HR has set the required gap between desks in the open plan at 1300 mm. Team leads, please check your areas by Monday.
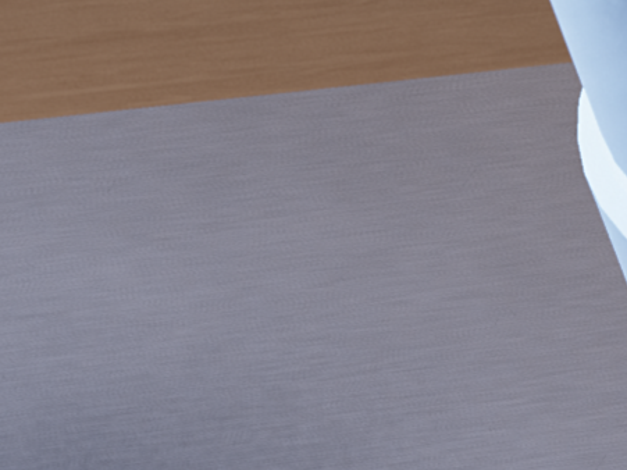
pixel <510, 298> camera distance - 890 mm
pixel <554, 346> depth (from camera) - 868 mm
